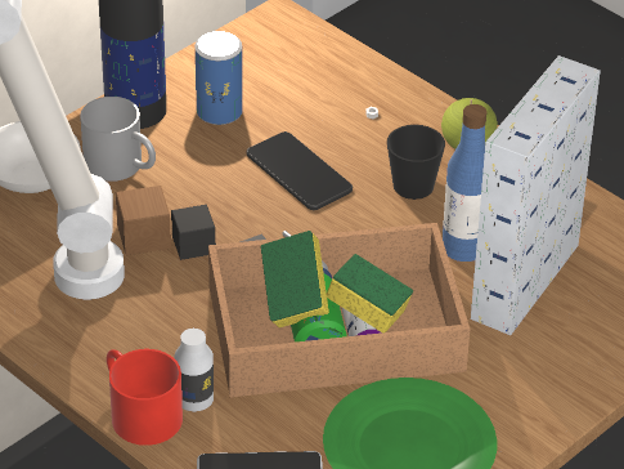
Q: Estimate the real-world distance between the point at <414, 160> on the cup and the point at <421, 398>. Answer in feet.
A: 1.3 ft
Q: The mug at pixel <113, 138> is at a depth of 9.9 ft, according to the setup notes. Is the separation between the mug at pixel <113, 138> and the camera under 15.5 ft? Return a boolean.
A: True
